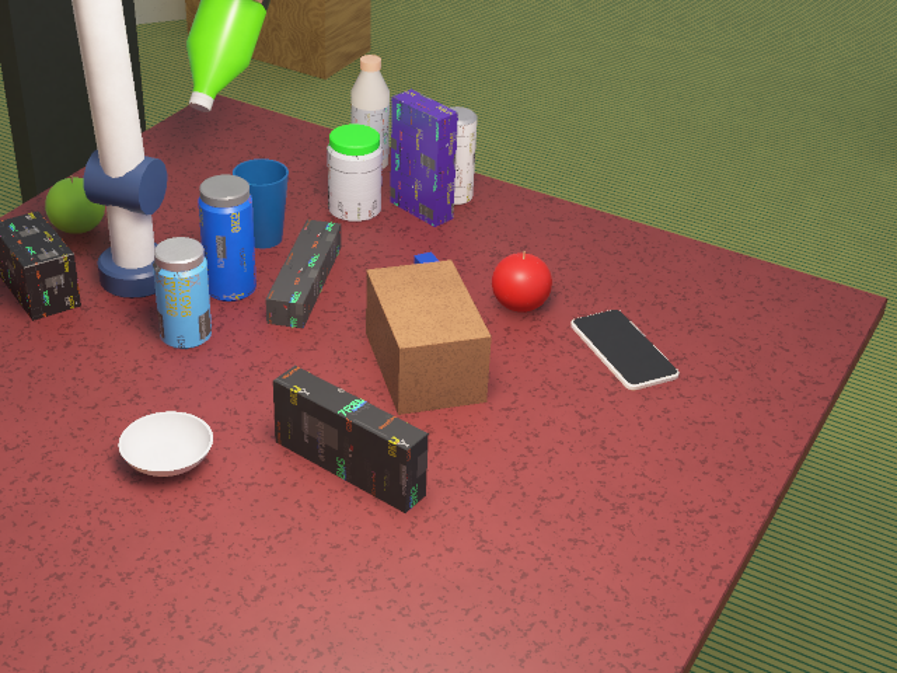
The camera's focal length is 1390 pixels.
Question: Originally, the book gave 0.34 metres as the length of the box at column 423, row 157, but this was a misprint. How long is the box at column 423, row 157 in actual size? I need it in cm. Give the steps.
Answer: Distance from the camera ≈ 192.1 cm
Edges: (420, 217), (425, 96)
Size in pixels = √((425 - 420)² + (217 - 96)²) = 121 px
True size = distance from the camera × size in pixels / focal length = 192.1 × 121 / 1390 = 16.7 cm
